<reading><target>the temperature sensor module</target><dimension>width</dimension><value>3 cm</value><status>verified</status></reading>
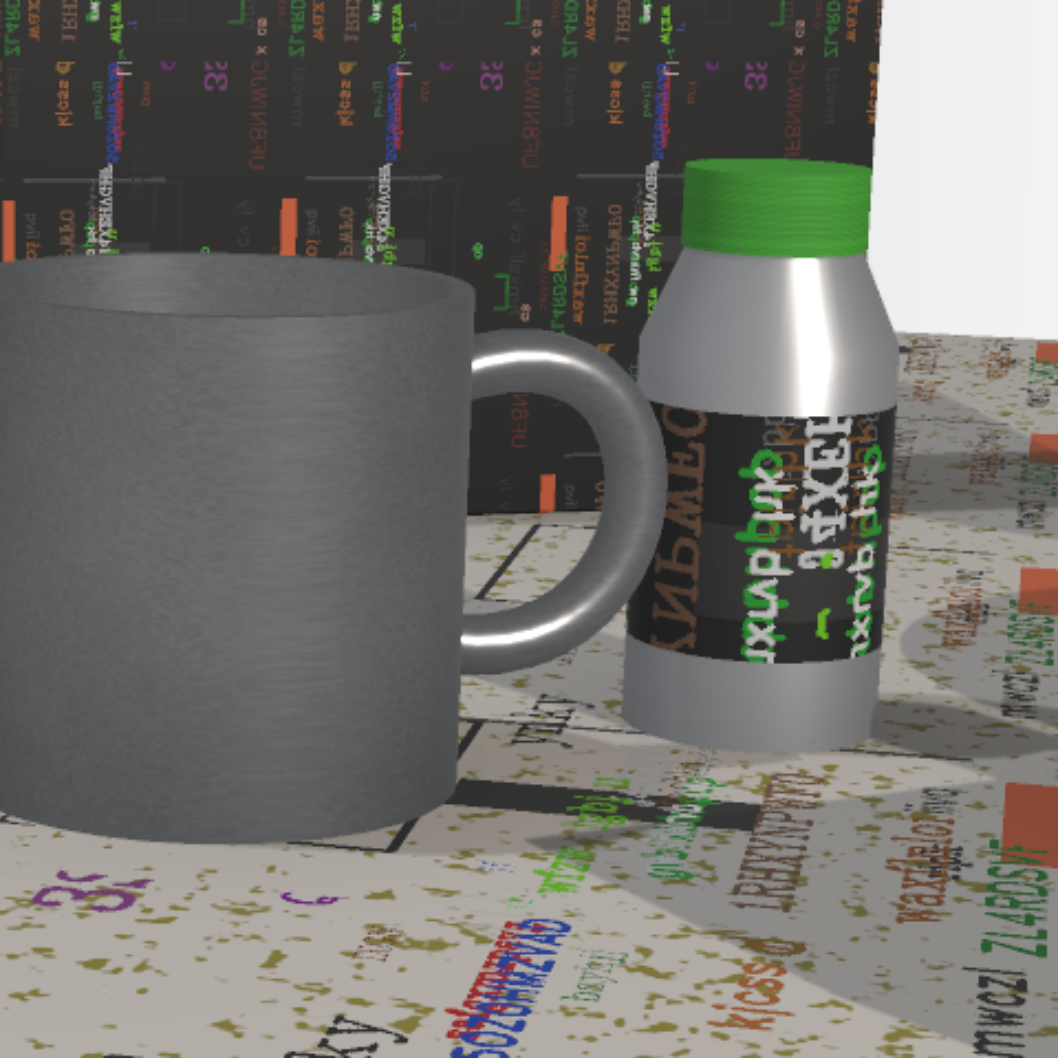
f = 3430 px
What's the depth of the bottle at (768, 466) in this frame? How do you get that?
Actual size ≈ 3.6 cm
Opposite edges: (667, 451), (891, 461)
Apparent size = √((891 − 667)² + (461 − 451)²) = 224 px
Distance from the camera = focal length × actual size ÷ apparent size = 3430 × 3.6 ÷ 224 = 55.1 cm
